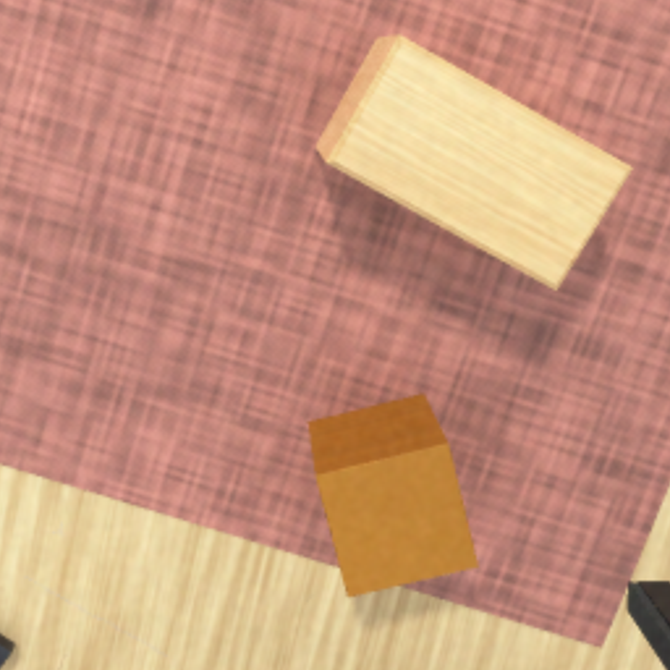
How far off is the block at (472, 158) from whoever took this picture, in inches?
roughly 8.1 in

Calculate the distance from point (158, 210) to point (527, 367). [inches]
roughly 4.5 in

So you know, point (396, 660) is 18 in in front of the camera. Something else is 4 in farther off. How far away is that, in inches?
22 in

